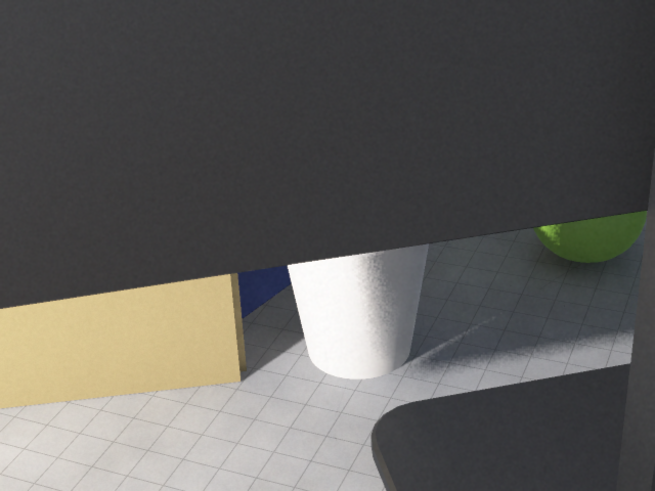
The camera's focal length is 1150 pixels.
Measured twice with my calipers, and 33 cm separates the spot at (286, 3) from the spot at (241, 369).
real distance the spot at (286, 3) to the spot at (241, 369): 33 cm
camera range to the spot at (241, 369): 68.5 cm
